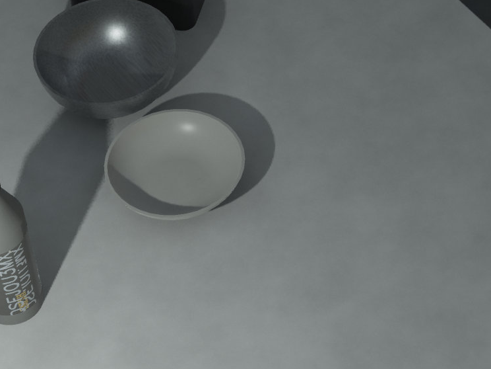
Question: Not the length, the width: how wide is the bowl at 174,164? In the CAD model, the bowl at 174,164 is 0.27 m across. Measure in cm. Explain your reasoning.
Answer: Actual size = 27.0 cm (from the question)
There's nothing to calculate: the width is 27.0 cm.
